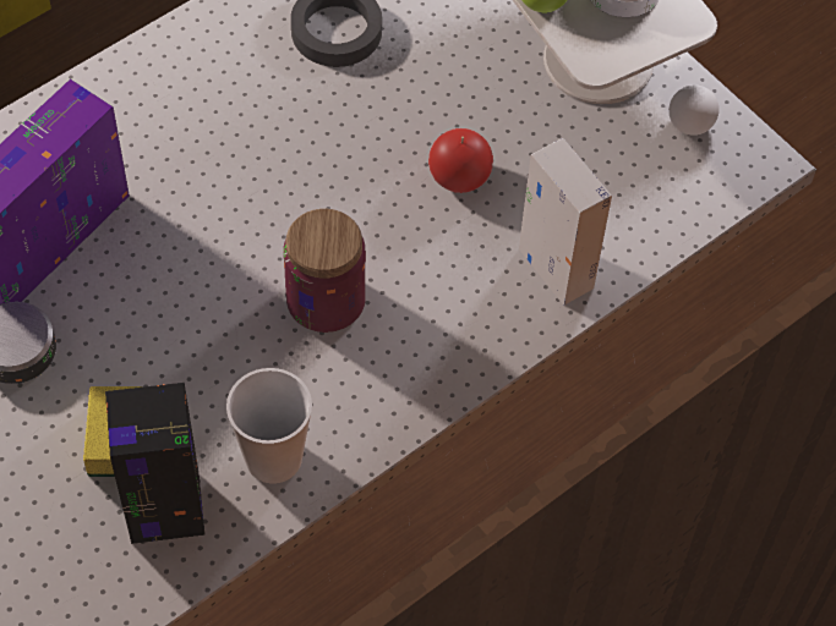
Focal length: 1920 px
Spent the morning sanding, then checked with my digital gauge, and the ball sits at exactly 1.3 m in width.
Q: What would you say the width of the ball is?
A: It looks closer to 0.06 m, so I'd double-check that 1.3 m.
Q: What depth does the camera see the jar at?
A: Approximately 1.96 m.
